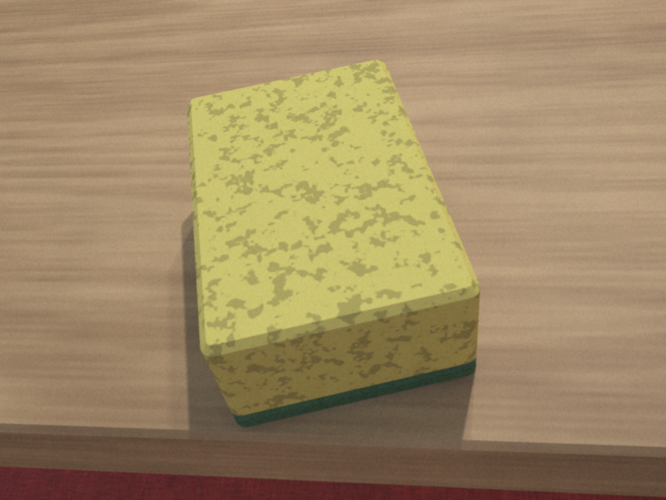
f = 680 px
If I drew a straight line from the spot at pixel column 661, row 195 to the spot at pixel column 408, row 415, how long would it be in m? 0.122 m.
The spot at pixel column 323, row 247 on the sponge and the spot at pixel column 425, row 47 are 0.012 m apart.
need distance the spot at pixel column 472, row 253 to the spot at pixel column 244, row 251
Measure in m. 0.083 m.
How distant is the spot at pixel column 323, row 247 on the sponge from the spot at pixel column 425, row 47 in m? That 0.012 m doesn't fit this picture. I'd estimate 0.166 m.
